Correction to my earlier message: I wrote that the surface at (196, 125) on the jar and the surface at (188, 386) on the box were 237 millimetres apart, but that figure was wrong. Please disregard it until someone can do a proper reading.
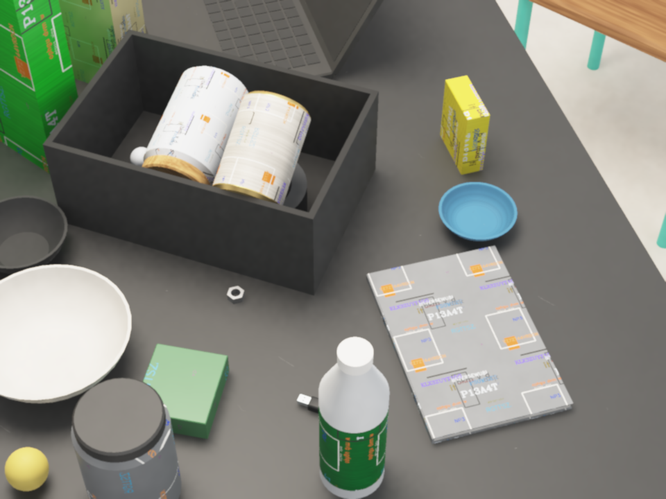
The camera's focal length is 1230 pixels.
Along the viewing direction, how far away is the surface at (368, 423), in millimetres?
1049 millimetres
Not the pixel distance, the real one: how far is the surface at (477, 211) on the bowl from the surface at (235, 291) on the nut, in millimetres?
288 millimetres
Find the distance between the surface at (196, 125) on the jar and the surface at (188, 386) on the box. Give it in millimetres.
277 millimetres
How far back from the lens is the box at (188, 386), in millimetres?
1190 millimetres
